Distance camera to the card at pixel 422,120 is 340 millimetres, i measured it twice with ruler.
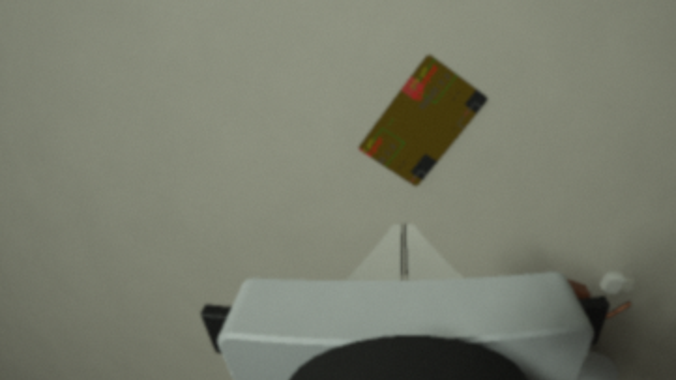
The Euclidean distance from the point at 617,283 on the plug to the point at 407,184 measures 255 millimetres.
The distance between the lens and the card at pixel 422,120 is 340 millimetres.
